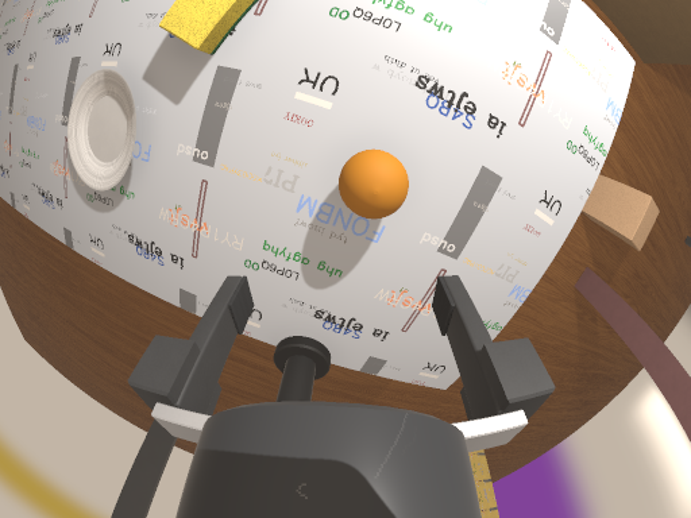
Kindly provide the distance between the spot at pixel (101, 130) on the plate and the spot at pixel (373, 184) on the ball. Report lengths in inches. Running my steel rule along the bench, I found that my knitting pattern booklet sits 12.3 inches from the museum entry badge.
~15.2 inches
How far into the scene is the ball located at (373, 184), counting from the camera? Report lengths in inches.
~8.6 inches
